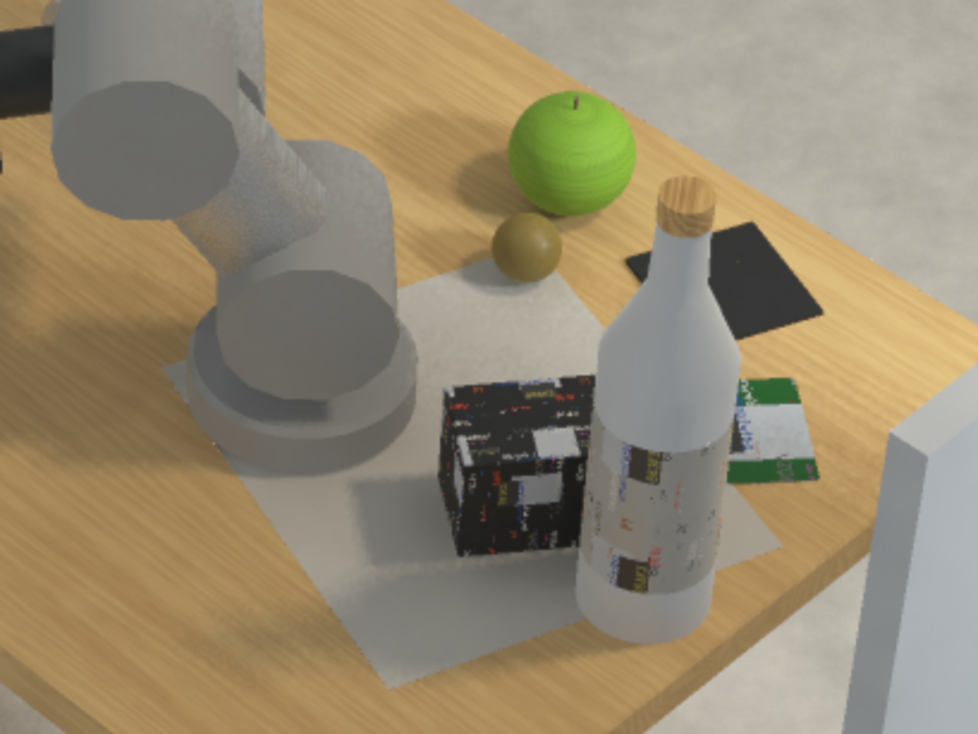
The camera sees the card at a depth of 8.7 feet.
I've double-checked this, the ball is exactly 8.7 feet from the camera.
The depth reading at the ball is 8.7 feet.
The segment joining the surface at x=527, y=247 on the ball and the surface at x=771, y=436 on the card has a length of 0.6 feet.
